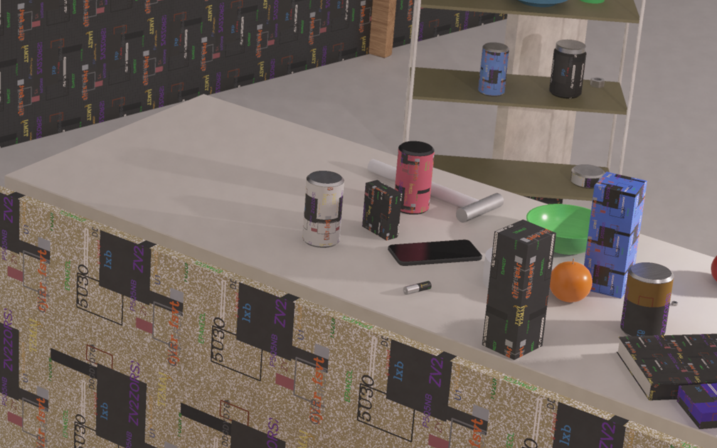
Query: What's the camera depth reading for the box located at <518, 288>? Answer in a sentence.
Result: The distance from the camera to the box located at <518, 288> is 3.12 meters.
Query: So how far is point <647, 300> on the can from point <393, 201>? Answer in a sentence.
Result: The straight-line distance between point <647, 300> on the can and point <393, 201> is 0.52 meters.
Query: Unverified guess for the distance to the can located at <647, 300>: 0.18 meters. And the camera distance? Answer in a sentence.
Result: The distance from the camera to the can located at <647, 300> is 3.22 meters.
